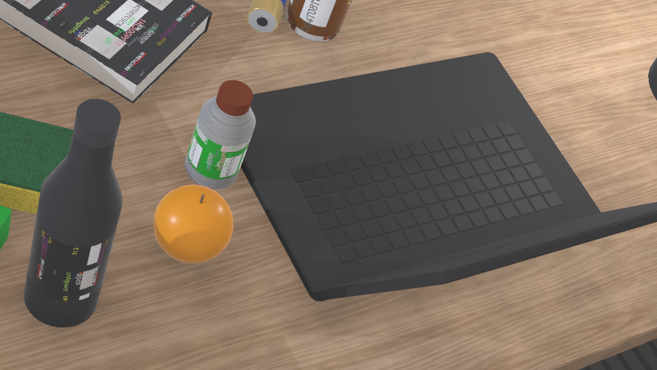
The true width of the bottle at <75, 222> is 0.06 m.
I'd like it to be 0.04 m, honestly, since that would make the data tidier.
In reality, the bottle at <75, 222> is 0.06 m wide.
